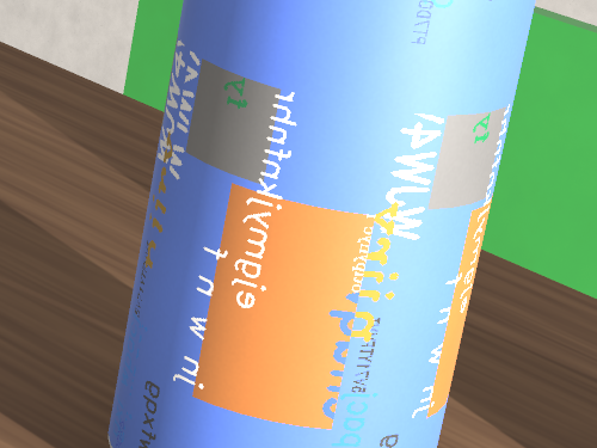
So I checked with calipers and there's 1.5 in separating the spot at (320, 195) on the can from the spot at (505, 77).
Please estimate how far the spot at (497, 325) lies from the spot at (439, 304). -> 5.4 in
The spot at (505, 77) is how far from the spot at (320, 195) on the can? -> 1.5 in
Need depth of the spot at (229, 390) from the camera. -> 15.4 in
